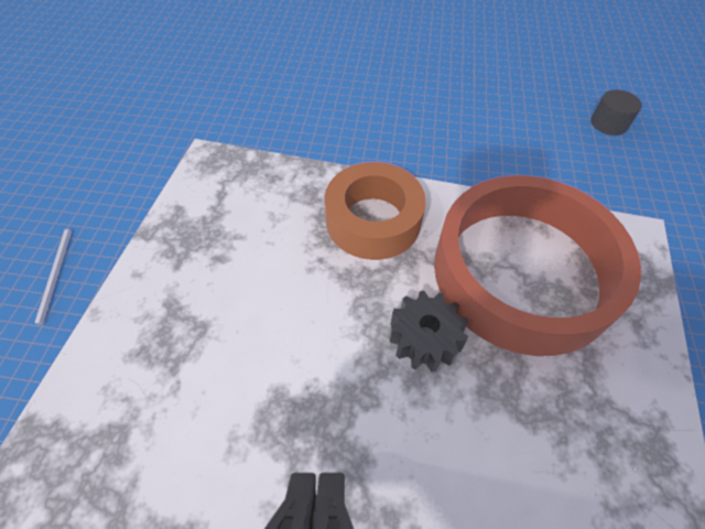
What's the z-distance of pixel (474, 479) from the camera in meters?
Approximately 0.18 meters.
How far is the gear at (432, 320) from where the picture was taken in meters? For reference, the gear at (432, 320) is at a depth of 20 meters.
That 20 meters doesn't fit this picture. I'd estimate 0.209 meters.
